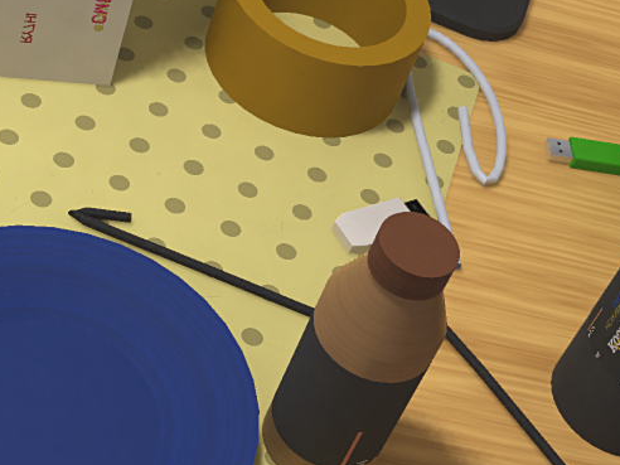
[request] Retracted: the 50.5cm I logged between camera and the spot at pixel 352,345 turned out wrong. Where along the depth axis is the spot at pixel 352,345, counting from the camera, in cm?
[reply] 57.1cm
